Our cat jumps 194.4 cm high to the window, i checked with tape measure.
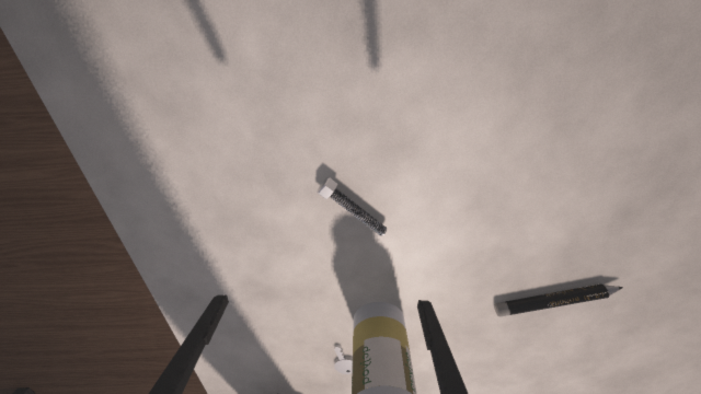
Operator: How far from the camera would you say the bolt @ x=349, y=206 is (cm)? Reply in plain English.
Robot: 18.7 cm or so.
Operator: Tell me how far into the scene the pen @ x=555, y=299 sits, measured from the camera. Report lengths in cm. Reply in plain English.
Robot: 22 cm or so.
